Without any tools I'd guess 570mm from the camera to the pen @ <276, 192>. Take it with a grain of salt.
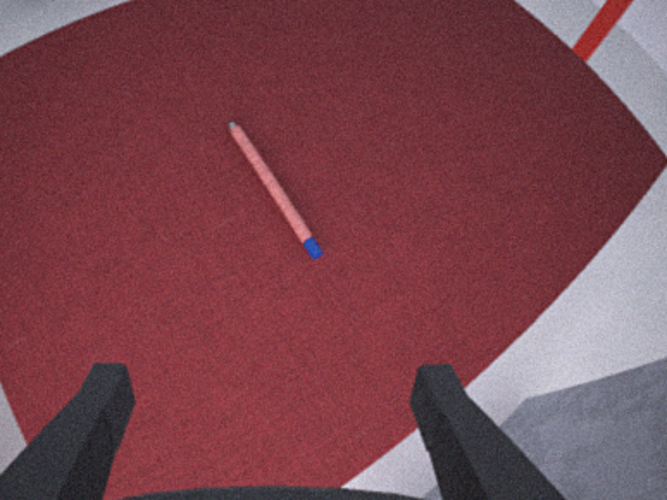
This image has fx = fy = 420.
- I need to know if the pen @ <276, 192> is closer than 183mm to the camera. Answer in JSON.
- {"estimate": false}
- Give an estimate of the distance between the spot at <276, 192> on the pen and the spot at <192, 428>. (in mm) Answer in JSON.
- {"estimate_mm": 167}
